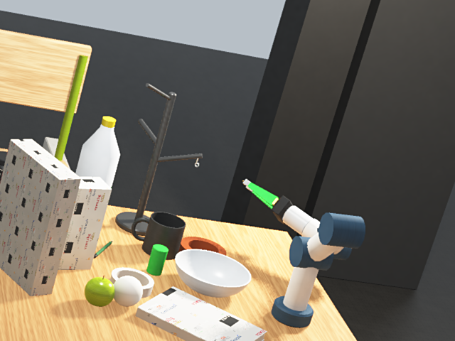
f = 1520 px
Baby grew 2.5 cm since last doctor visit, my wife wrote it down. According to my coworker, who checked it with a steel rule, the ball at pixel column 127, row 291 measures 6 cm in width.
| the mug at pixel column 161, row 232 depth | 365 cm |
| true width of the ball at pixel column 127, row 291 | 6 cm |
